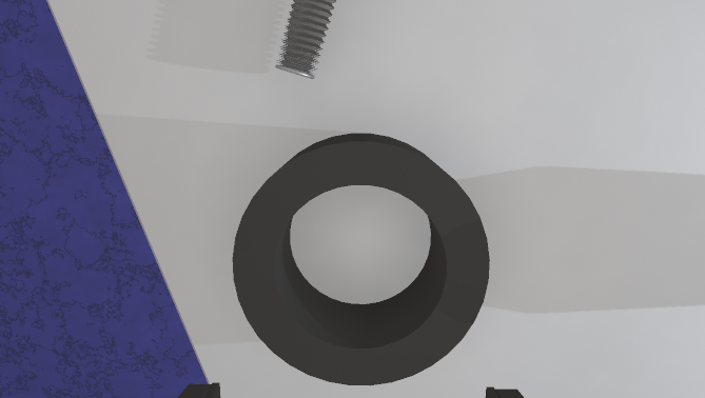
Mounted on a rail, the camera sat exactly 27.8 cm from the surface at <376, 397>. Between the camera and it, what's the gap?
27.8 cm.
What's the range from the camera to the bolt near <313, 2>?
Roughly 21.2 cm.
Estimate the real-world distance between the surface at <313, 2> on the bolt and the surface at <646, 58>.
Roughly 16.7 cm.
